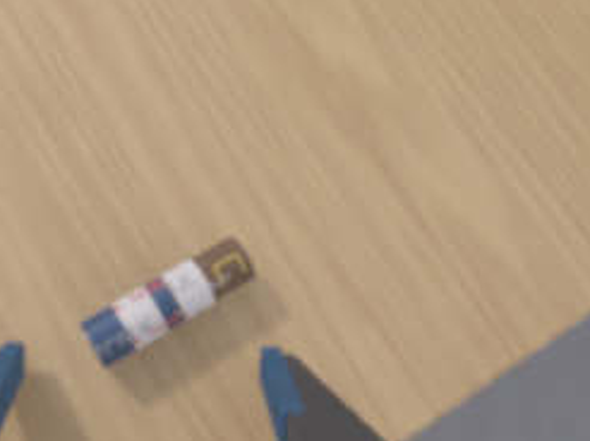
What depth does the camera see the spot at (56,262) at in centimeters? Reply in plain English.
It's 16.5 cm away.
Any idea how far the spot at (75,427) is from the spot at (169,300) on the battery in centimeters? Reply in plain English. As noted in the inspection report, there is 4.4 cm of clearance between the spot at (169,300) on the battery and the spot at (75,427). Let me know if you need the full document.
According to the information above, 4.4 cm.
